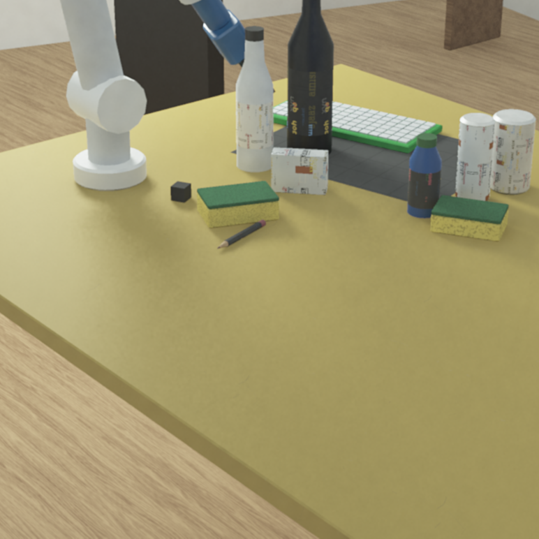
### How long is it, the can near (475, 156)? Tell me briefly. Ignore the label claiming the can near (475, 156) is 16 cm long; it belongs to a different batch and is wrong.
Looks like 13 cm.

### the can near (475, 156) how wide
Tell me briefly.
My estimate is 5 cm.

